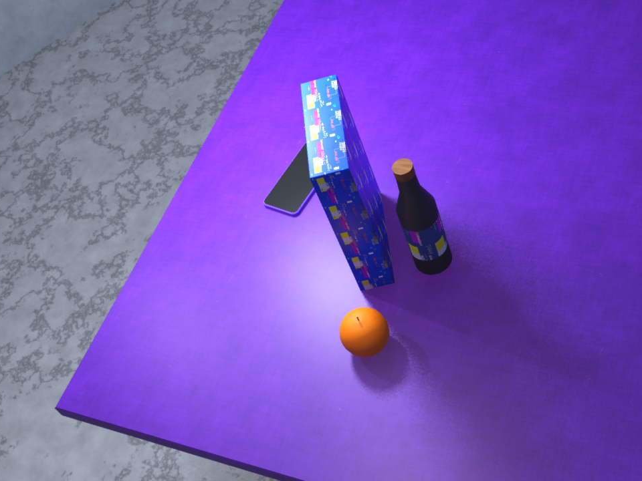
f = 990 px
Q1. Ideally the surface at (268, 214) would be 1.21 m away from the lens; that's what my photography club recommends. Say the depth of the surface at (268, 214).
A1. 1.73 m.

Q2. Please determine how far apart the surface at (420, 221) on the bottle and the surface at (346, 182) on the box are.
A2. Approximately 0.15 m.

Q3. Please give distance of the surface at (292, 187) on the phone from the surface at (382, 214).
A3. About 0.2 m, straight-line.

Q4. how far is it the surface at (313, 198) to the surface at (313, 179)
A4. I get 0.36 m.

